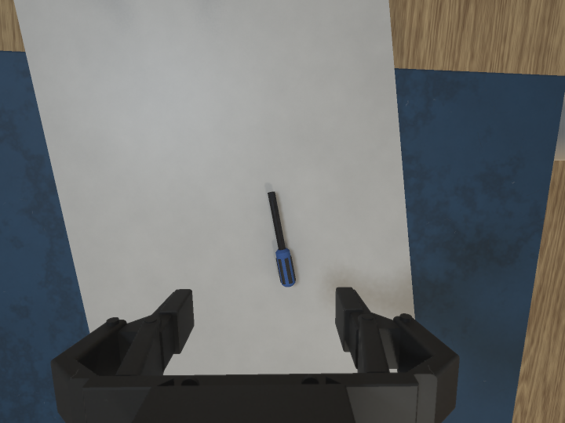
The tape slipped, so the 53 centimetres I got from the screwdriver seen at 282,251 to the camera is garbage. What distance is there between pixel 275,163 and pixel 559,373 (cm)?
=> 137 centimetres.
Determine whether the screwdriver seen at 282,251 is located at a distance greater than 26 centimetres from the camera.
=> Yep.
